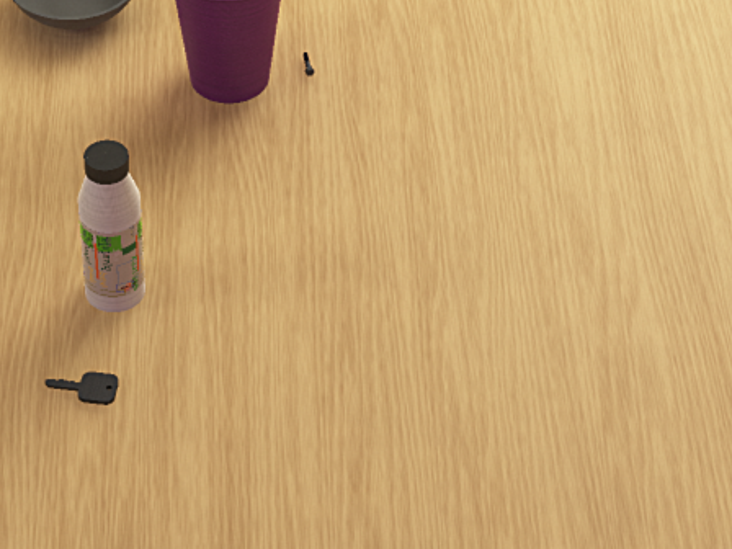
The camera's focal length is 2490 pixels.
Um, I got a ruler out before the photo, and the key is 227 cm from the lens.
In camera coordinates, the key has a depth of 227 cm.
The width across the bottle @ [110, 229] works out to 6 cm.
